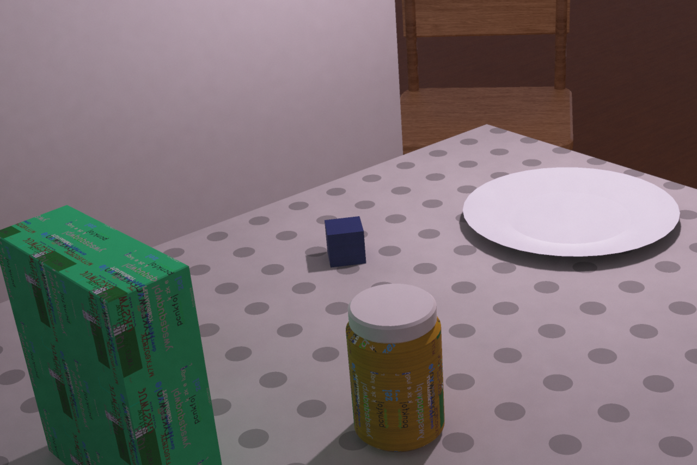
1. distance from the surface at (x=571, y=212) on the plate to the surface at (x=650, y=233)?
roughly 0.106 metres
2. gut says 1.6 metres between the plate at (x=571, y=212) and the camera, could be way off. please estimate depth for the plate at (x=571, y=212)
roughly 1.095 metres
